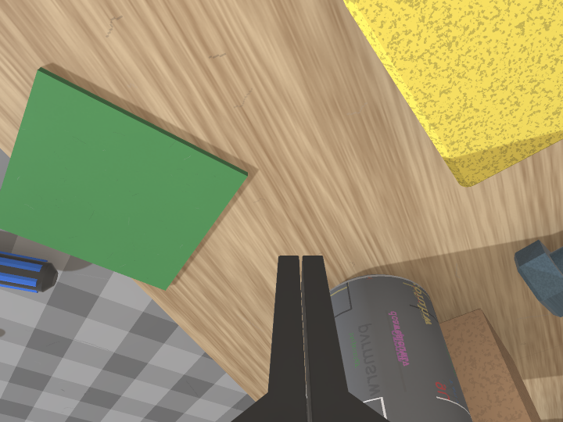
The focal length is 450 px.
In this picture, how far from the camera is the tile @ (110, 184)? 157 mm
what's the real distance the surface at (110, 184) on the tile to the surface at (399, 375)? 119 mm
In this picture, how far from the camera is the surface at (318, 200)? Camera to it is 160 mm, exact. 160 mm
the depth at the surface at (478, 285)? 190 mm
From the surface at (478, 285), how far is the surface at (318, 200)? 84 mm
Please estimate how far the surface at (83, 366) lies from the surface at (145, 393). 38 mm
